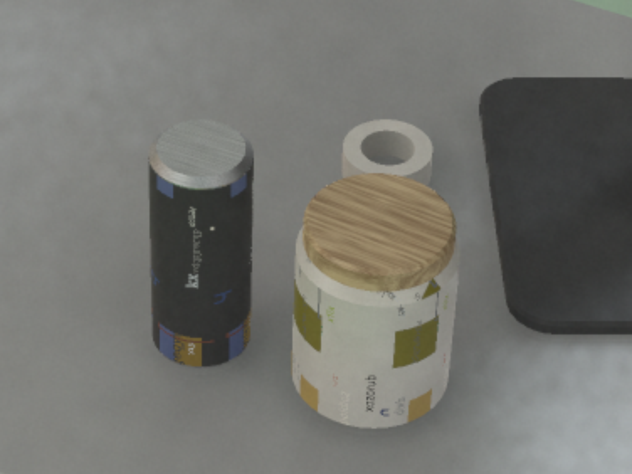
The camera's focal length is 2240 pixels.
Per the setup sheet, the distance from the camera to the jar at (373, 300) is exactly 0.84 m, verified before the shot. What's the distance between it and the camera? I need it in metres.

0.84 m

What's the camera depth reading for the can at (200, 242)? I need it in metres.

0.862 m

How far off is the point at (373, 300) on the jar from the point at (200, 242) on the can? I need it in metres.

0.073 m

